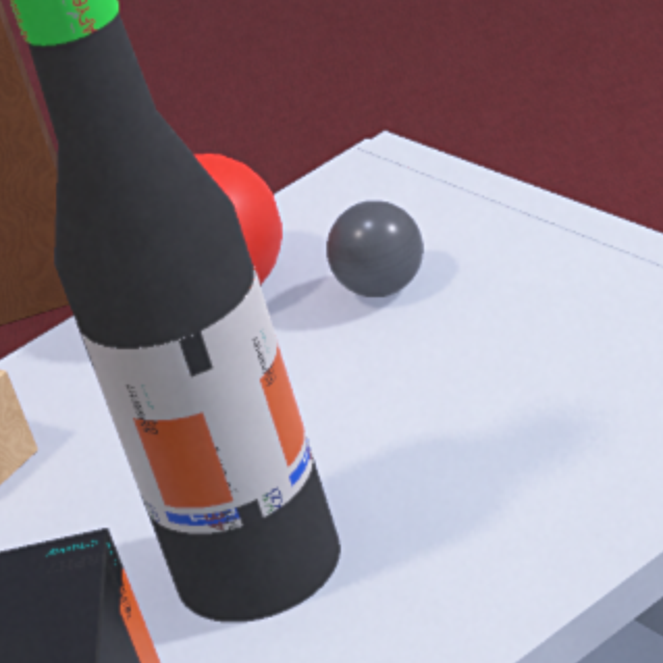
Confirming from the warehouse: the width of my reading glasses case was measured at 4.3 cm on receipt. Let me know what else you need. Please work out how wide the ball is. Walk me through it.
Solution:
Distance from the camera ≈ 81.2 cm
Edge pixels: (327, 248), (422, 248)
Span in pixels = 422 − 327 = 95 px
Focal length ≈ 2010 px
True span = distance from the camera × span in pixels ÷ focal length = 81.2 × 95 ÷ 2010 = 3.8 cm
